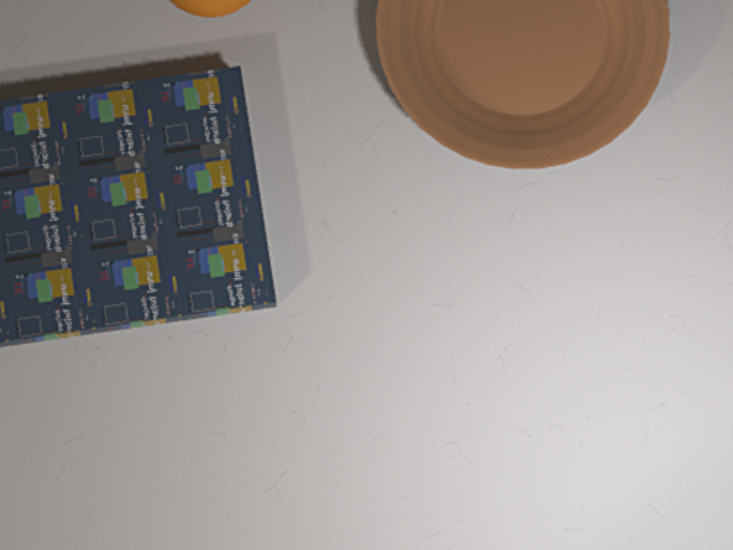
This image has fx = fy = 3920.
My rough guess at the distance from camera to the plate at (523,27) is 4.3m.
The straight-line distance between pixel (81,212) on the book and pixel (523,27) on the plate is 0.3m.
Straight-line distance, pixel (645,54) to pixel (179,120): 0.3m.
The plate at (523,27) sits 2.7m from the camera.
